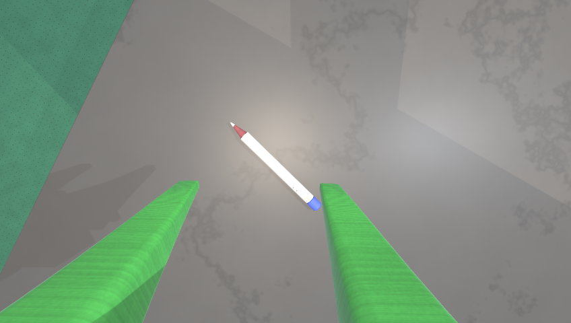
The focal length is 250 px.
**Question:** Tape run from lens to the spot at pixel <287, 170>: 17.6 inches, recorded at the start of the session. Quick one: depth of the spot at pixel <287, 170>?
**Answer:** Depth: 17.6 inches.

